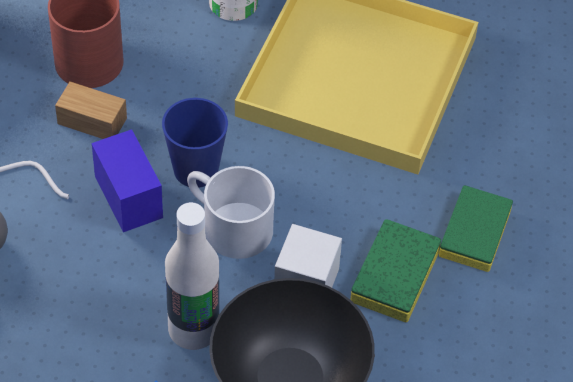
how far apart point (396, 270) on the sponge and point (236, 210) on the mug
0.22 m.

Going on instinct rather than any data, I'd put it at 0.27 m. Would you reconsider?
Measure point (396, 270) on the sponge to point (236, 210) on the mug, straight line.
0.22 m.

